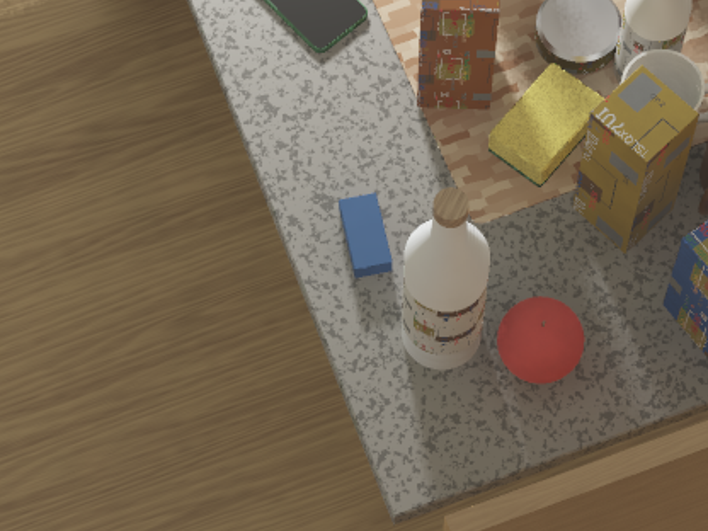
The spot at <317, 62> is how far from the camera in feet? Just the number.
8.1

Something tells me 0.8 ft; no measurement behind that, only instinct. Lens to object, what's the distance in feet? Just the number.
8.1

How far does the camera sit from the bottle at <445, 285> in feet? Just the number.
7.1

